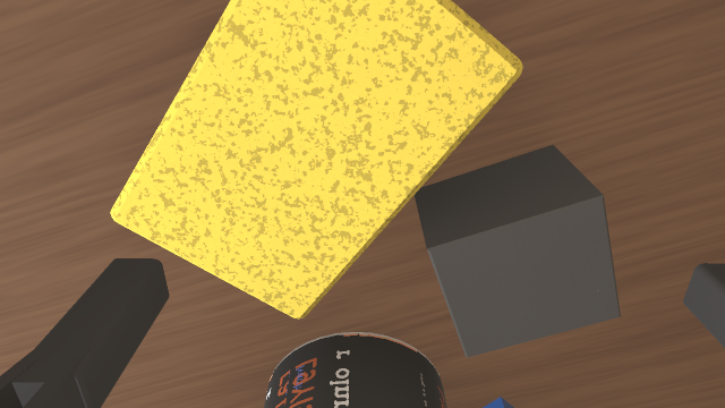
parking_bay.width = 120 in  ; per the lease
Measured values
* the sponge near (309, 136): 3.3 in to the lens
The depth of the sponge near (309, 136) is 3.3 in.
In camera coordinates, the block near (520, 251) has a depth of 3.5 in.
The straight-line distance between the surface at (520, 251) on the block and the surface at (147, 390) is 4.5 in.
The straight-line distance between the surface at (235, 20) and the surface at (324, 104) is 0.7 in.
